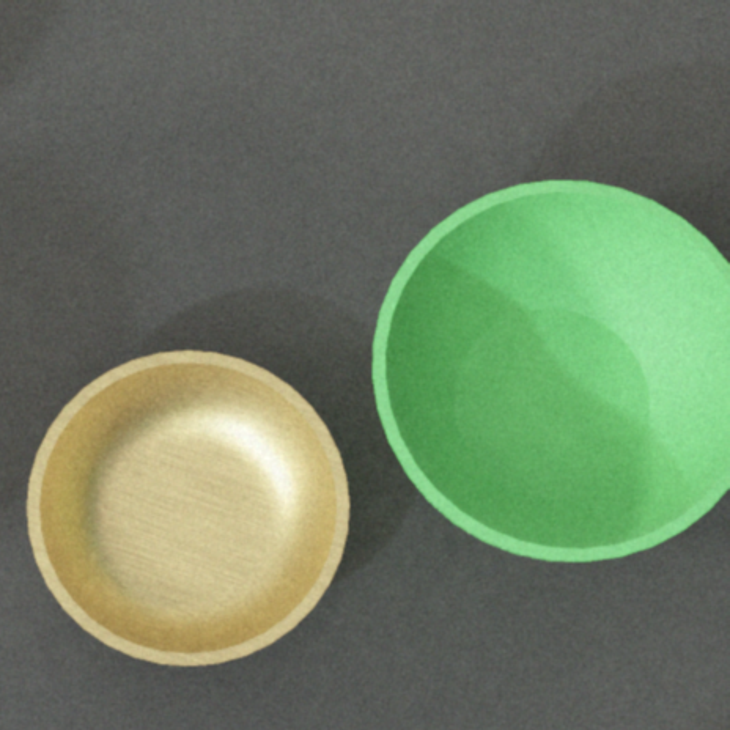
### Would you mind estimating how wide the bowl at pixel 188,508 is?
7.9 centimetres

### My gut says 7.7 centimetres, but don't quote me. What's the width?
7.9 centimetres

